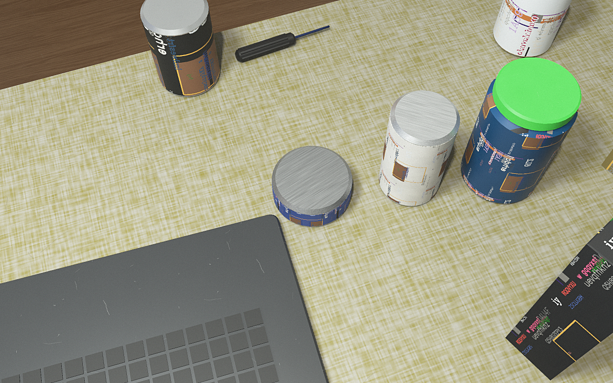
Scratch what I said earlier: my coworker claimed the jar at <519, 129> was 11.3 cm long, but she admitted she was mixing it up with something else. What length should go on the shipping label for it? 15.9 cm
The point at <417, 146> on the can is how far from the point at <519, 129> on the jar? 9.3 cm
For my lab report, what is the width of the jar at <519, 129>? 8.2 cm
